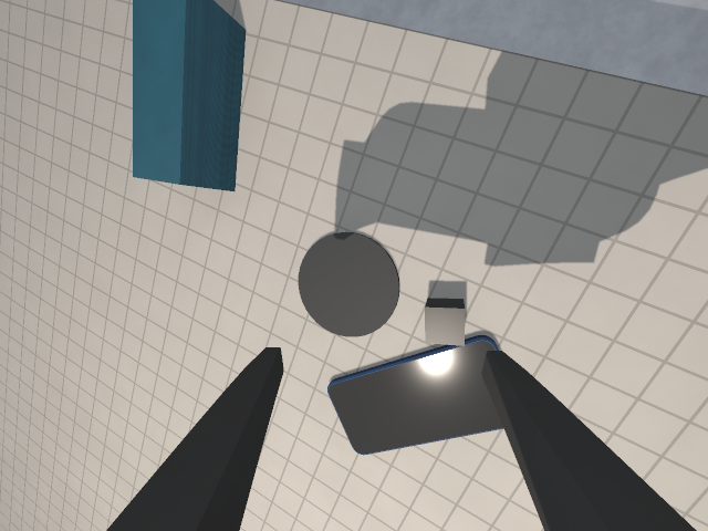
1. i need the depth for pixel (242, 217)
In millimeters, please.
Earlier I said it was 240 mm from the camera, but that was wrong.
272
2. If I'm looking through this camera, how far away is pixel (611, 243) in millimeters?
189
